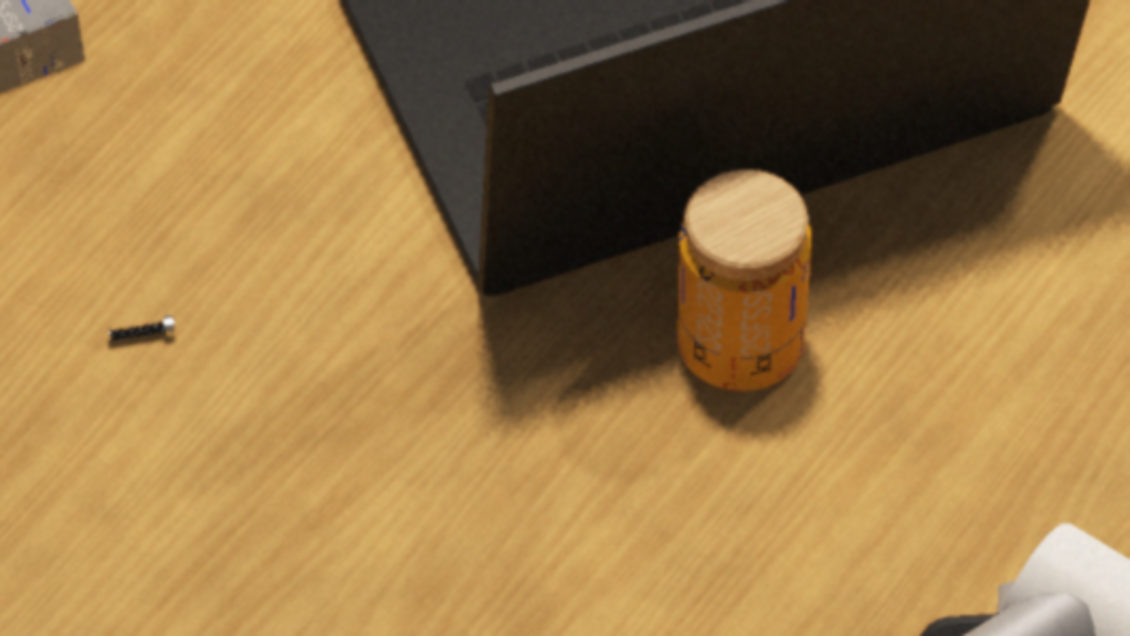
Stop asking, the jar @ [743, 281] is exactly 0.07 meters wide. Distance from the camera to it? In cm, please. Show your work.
Actual span = 7.0 cm (from the question)
Opposite edges: (679, 280), (807, 280)
Span in pixels = 807 - 679 = 128 px
Focal length ≈ 4420 px
Depth = focal length * actual span / span in pixels = 4420 * 7.0 / 128 = 241.7 cm
